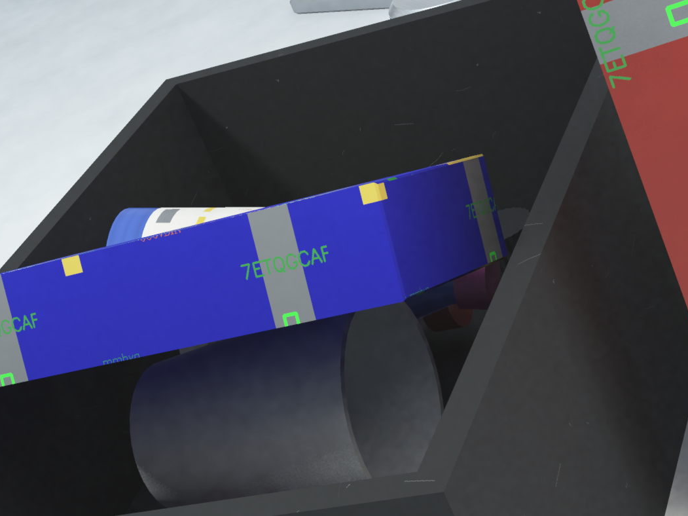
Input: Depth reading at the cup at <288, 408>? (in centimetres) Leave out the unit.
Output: 64.3
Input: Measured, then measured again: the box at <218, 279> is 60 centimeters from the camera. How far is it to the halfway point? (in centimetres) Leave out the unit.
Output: 30
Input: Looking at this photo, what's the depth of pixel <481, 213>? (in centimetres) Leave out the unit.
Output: 64.2
